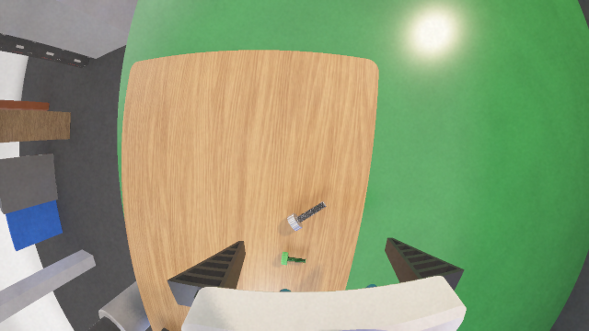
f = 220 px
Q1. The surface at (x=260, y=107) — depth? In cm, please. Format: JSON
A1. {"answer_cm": 17.9}

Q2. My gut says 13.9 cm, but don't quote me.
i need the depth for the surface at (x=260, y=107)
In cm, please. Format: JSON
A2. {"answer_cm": 17.9}

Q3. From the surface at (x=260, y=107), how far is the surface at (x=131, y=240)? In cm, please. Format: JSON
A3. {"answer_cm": 23}

